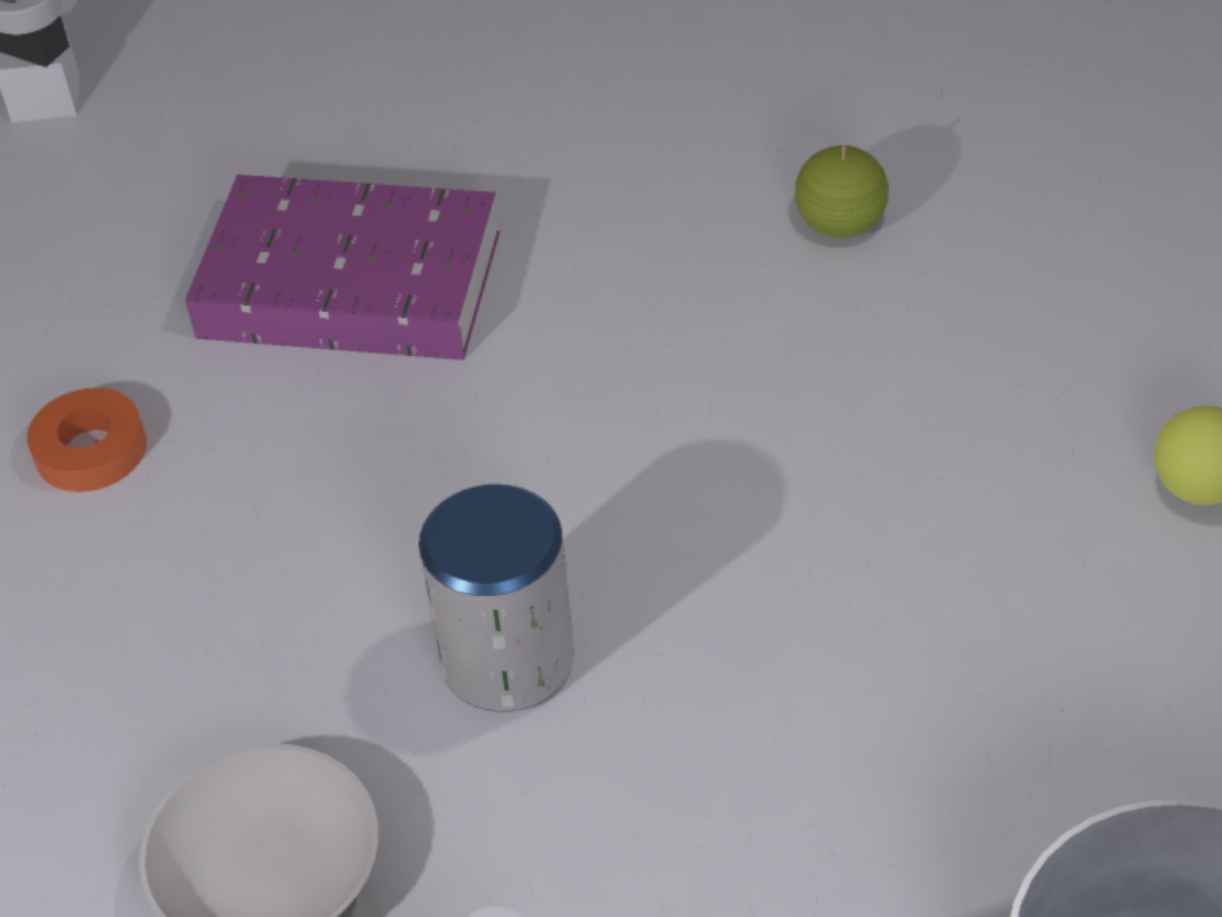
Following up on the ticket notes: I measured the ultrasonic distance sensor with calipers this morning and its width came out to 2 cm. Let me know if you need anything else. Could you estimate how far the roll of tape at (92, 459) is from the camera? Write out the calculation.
Physical size: about 6.7 cm
Opposite edges: (32, 458), (141, 421)
Size in pixels = sqrt((141 - 32)^2 + (458 - 421)^2) = 115 px
Focal length: about 2060 px
Distance = focal length * physical size / size in pixels = 2060 * 6.7 / 115 = 120.0 cm
